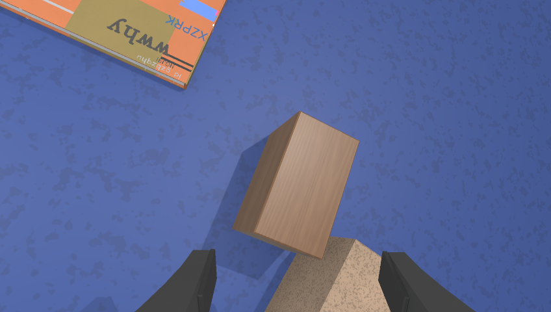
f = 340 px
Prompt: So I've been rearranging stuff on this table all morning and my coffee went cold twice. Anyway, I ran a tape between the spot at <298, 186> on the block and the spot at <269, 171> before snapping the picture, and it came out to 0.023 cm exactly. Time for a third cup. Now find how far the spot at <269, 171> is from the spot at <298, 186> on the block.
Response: About 0.023 metres, going by the photo. Is 0.023 cm a typo?

